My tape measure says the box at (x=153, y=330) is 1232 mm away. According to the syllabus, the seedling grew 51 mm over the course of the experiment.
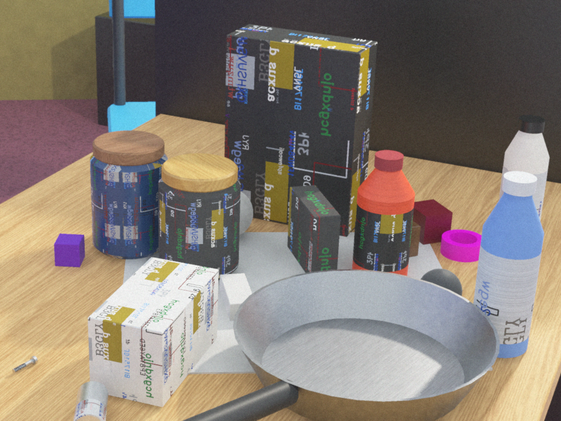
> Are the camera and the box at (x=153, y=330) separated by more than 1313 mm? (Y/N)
N
